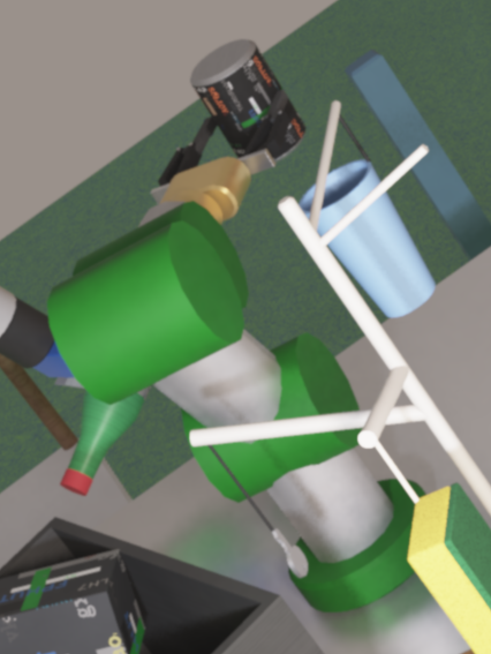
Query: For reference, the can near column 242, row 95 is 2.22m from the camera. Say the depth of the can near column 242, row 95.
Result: 2.22m.
